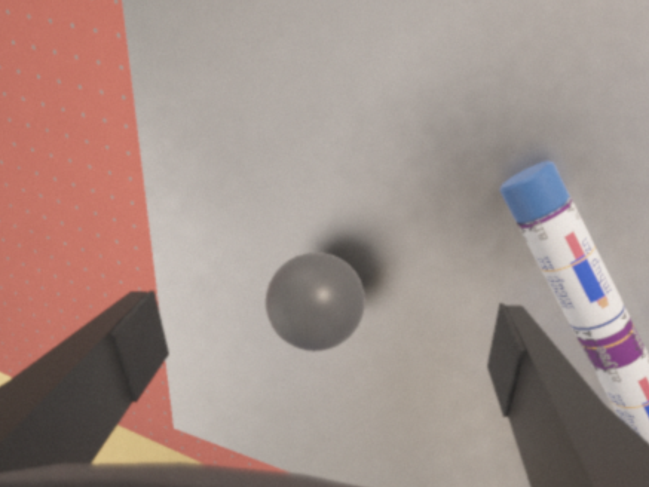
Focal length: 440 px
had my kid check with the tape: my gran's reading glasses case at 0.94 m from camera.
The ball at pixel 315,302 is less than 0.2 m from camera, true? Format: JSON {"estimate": true}
